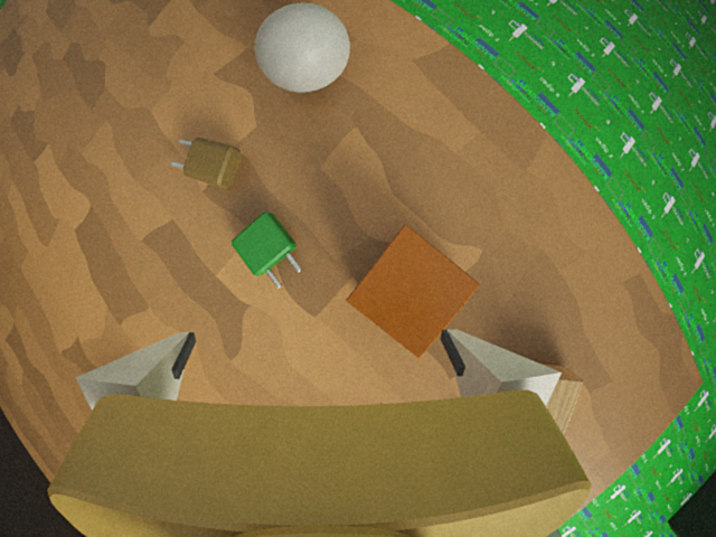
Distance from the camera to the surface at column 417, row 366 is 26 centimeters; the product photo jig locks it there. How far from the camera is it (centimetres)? 26 centimeters
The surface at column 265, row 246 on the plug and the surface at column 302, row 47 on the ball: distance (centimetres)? 13.8 centimeters
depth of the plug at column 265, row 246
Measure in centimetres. 24.7 centimeters
